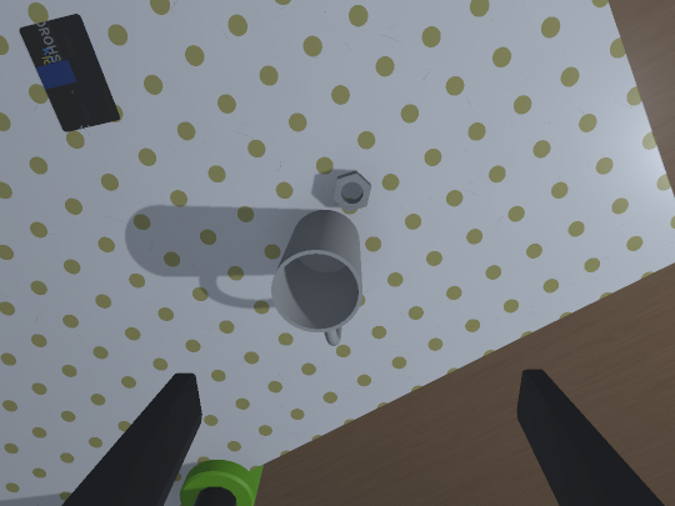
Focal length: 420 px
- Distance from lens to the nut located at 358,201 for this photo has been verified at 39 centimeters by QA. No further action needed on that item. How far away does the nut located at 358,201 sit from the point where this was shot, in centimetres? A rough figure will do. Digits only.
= 39
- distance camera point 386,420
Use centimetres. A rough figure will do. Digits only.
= 130
